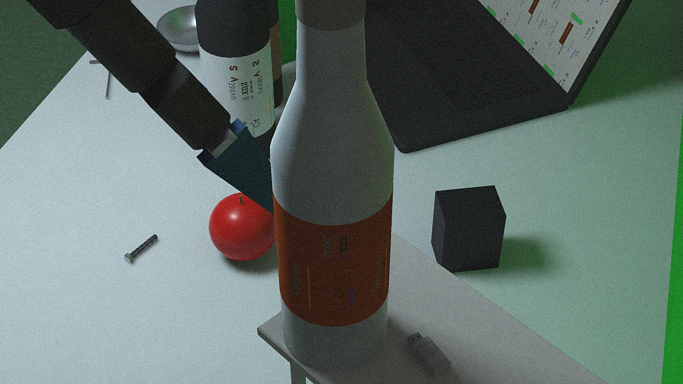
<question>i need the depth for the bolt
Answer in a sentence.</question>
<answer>It's roughly 0.99 m from the lens.</answer>
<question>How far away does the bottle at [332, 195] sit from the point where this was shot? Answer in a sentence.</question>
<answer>The camera is 0.442 m from the bottle at [332, 195].</answer>
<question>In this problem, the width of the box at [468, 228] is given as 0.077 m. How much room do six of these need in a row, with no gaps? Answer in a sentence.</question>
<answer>Going by the figure you gave, it's 0.462 m.</answer>
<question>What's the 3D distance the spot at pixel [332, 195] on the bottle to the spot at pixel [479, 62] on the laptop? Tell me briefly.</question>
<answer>0.819 m</answer>
